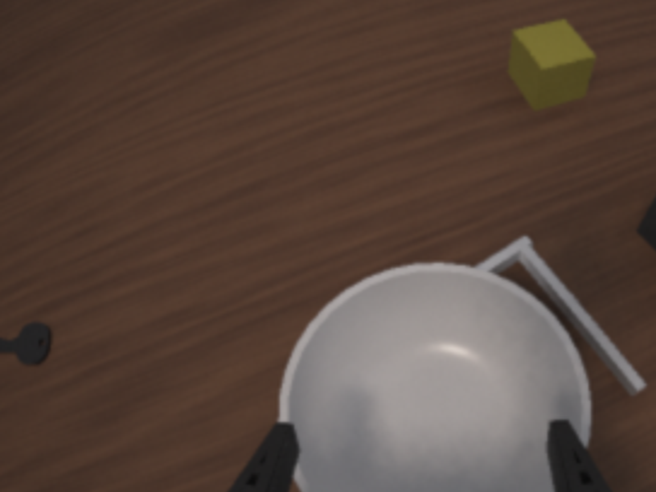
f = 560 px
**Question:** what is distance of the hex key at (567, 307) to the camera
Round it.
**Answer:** 20 cm

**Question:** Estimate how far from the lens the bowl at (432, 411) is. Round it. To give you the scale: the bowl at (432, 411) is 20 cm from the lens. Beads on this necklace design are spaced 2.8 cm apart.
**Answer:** 20 cm

